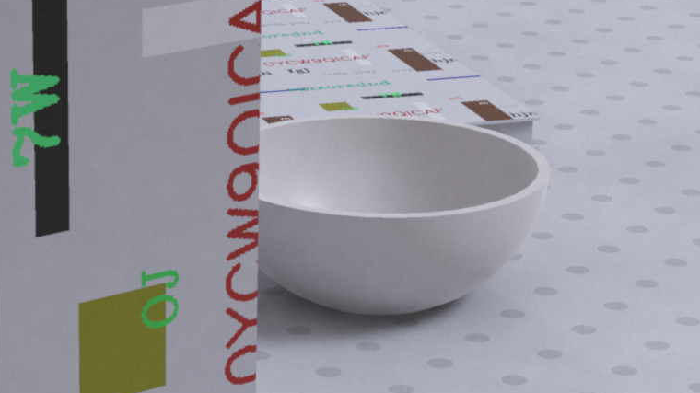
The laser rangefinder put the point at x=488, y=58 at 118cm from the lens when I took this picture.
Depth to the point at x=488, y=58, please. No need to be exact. 118cm
